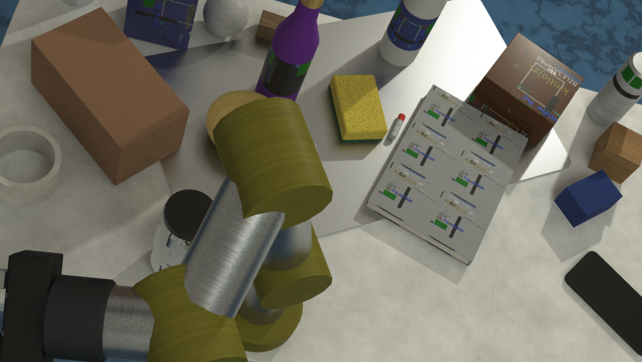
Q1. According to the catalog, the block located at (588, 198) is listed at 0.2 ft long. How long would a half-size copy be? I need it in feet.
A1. 0.1 ft.

